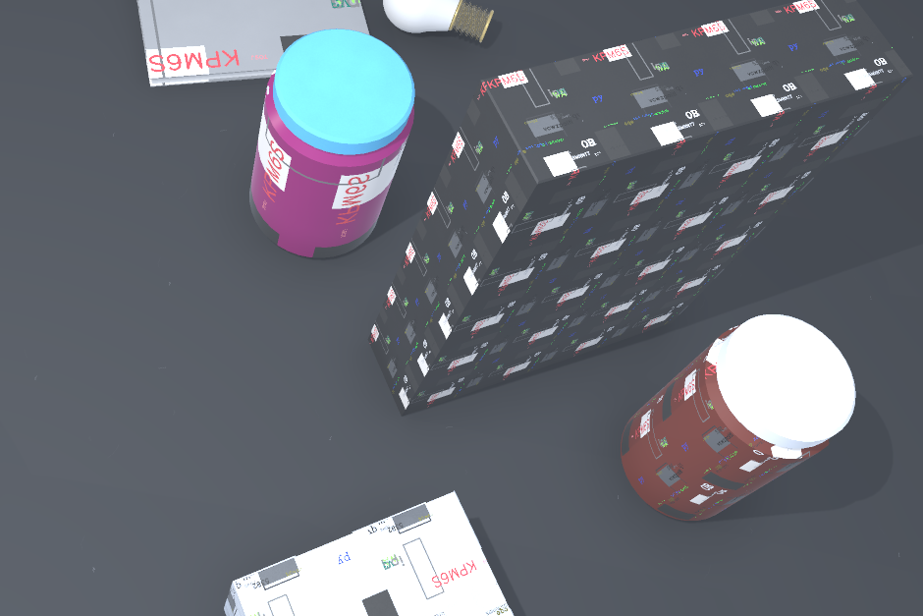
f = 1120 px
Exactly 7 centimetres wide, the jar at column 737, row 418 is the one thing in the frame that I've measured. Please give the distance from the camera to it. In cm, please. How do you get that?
True span ≈ 7.0 cm (from the question)
Edges: (698, 356), (772, 478)
Span in the image = √((772 - 698)² + (478 - 356)²) = 143 px
Distance = focal length · true span / span in the image = 1120 · 7.0 / 143 = 54.8 cm
